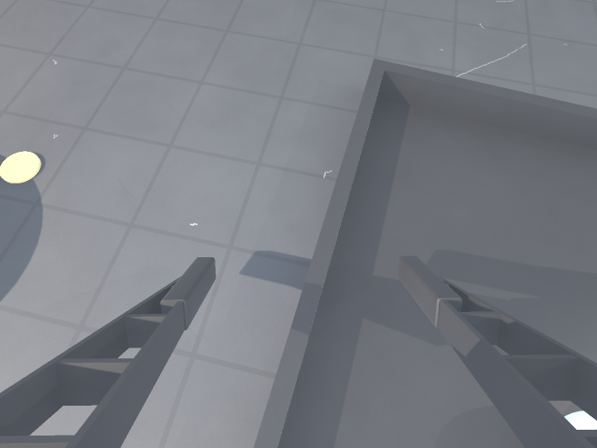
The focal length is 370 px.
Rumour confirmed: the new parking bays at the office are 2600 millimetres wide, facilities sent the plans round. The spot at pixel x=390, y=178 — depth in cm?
20.1
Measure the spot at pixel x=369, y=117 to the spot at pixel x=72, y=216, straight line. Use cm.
16.2
